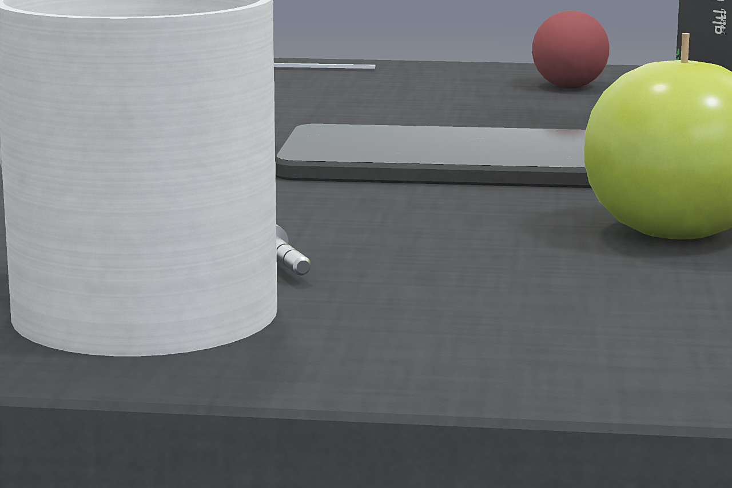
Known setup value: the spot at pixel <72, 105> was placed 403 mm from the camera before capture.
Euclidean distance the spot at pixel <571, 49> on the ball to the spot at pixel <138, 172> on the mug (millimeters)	369
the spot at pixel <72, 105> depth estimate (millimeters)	403
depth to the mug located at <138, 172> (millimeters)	406
